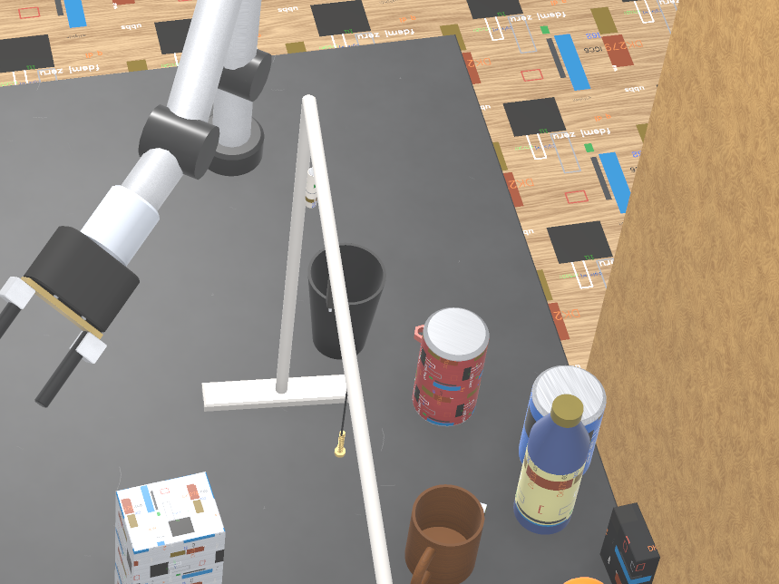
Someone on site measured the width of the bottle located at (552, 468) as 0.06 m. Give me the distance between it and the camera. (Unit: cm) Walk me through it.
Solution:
Actual size: about 6.0 cm (given)
Edges: (524, 457), (582, 470)
Apparent size = sqrt((582 - 524)^2 + (470 - 457)^2) = 59 px
Focal length: about 2520 px
Distance from the camera = focal length * actual size / apparent size = 2520 * 6.0 / 59 = 256.3 cm
